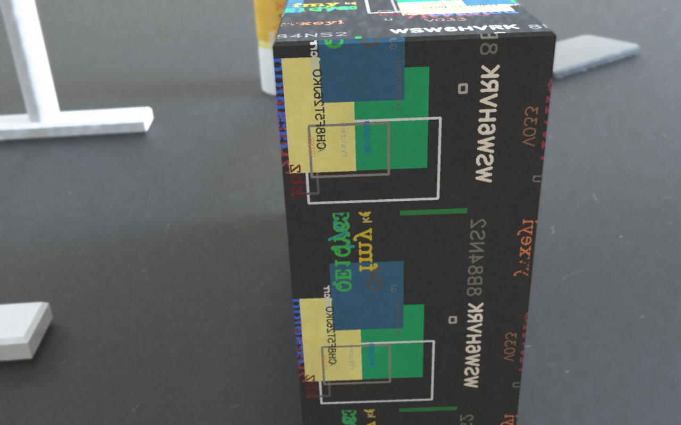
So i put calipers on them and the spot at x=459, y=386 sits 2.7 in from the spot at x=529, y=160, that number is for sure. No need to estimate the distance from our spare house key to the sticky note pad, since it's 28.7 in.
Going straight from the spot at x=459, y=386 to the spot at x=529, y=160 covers 2.7 in.
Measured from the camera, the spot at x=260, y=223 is 16.2 in away.
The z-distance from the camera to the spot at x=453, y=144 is 6.4 in.
